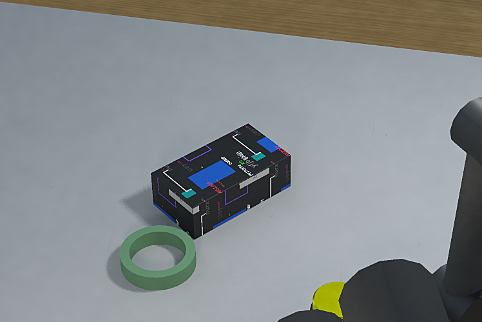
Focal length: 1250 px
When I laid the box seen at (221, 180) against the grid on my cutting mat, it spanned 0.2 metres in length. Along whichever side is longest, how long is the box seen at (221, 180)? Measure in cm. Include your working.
Physical size ≈ 20.0 cm (given)
There's nothing to calculate: the length is 20.0 cm.
